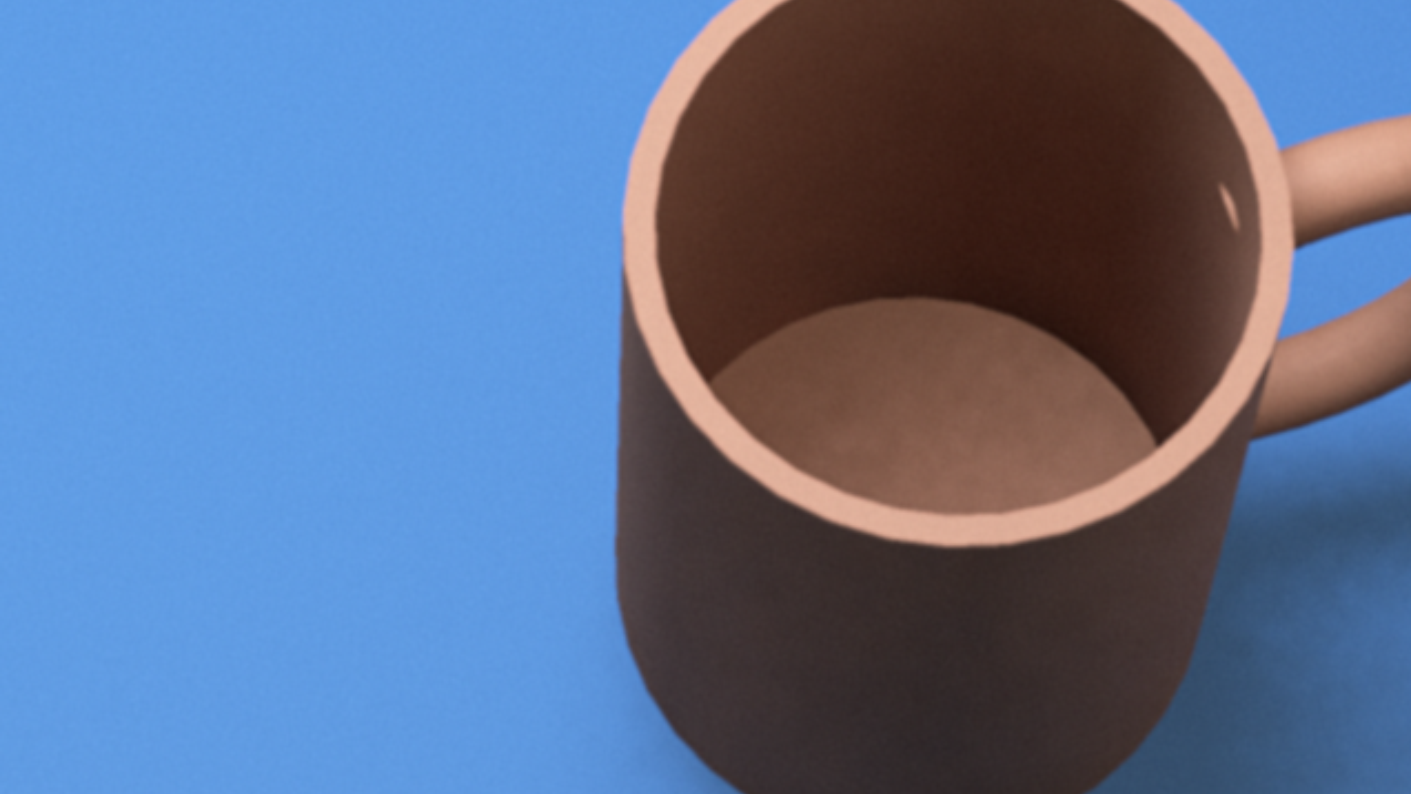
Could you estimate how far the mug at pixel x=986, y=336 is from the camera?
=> ~76.4 cm.
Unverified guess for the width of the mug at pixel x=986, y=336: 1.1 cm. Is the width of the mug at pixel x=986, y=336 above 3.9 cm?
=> Yep.
